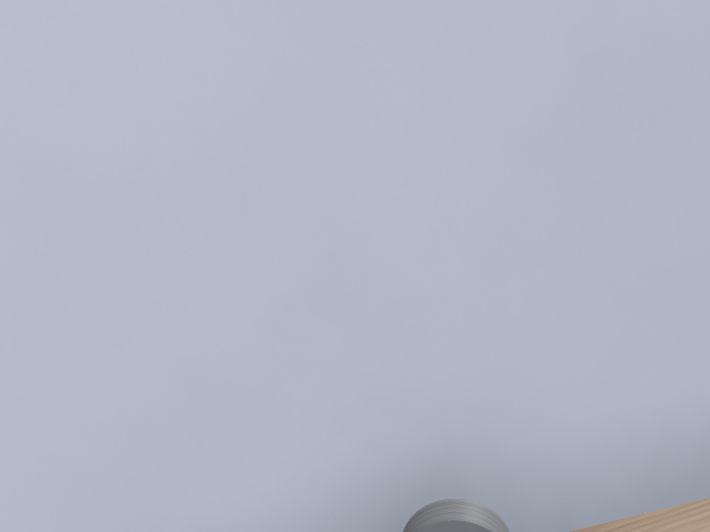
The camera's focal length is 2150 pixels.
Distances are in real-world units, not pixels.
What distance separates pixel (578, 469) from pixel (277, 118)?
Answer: 145 mm
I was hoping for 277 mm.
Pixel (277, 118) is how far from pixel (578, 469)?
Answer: 145 mm
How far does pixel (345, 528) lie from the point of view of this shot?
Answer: 601 mm
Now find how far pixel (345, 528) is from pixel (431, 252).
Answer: 84 mm
